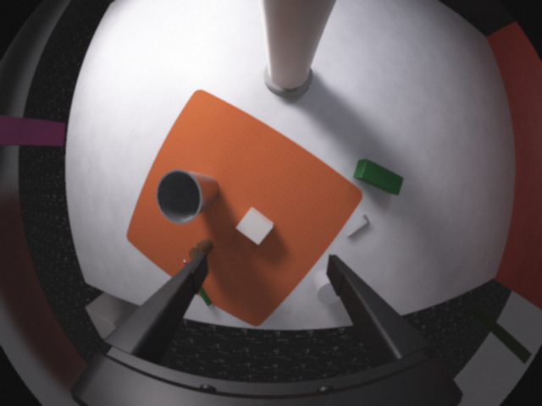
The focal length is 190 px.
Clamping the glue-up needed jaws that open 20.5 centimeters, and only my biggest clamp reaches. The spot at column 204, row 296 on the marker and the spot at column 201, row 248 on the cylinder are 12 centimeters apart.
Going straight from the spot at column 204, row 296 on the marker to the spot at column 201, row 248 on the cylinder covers 12 centimeters.
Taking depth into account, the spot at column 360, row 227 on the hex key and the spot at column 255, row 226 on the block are 17.1 centimeters apart.
